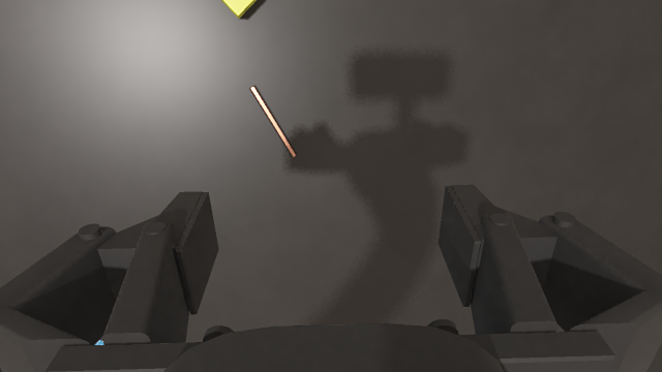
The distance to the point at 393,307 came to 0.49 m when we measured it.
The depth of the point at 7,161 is 0.37 m.
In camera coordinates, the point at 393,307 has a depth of 0.49 m.
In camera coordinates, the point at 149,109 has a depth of 0.38 m.
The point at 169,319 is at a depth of 0.09 m.
